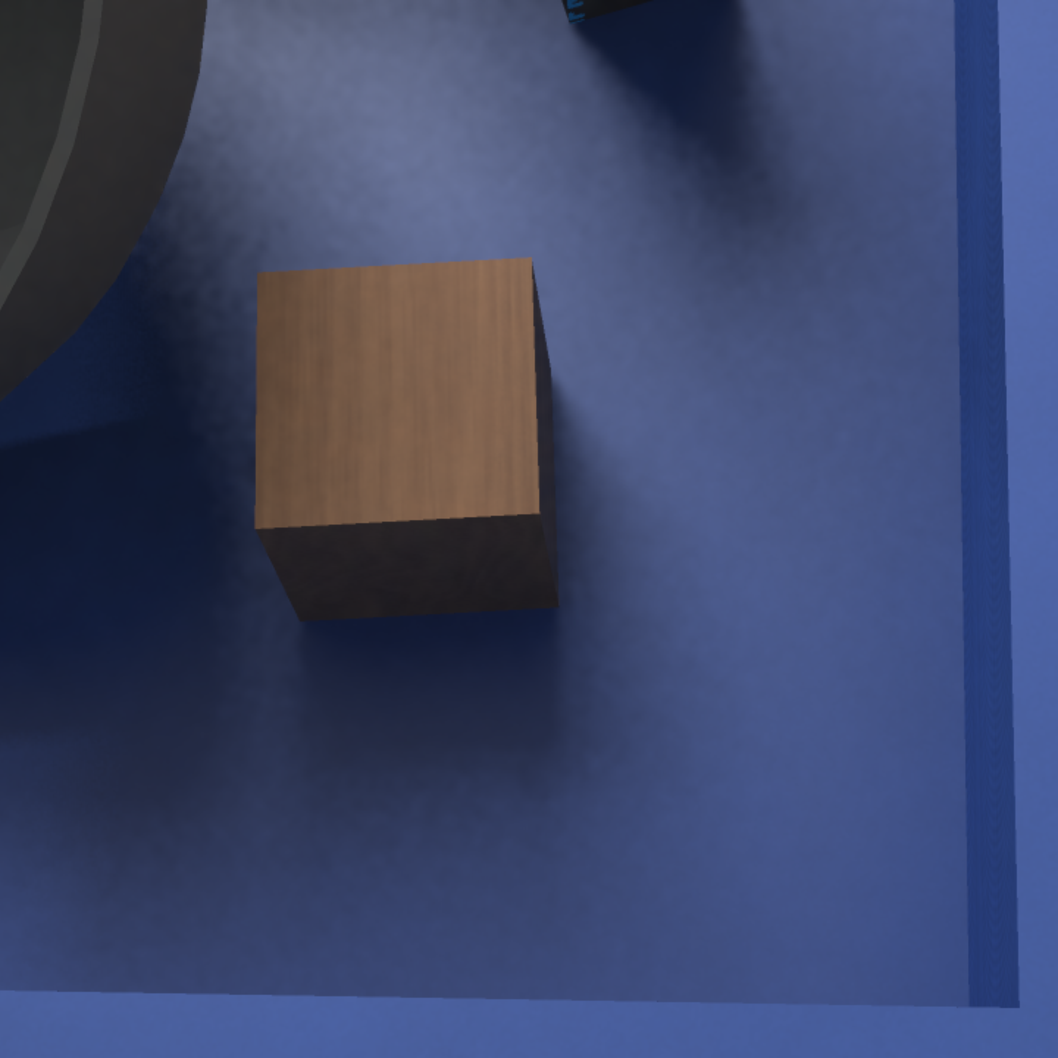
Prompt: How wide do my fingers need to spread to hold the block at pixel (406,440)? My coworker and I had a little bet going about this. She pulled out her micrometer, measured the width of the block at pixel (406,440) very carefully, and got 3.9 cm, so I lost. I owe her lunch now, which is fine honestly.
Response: 3.9 cm

